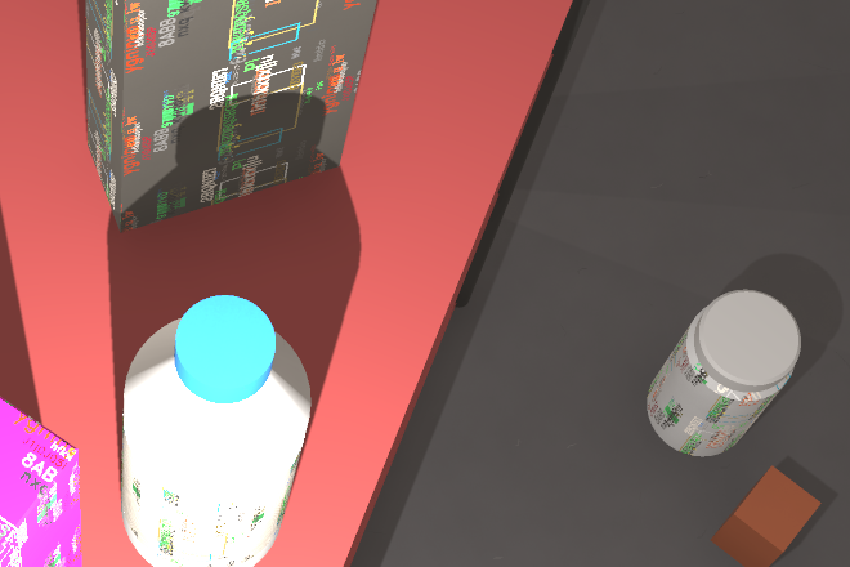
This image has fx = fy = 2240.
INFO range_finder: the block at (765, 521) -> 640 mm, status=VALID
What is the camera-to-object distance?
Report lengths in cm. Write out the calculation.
Distance from the camera = 64.0 cm (your figure)
So the depth is 64.0 cm.
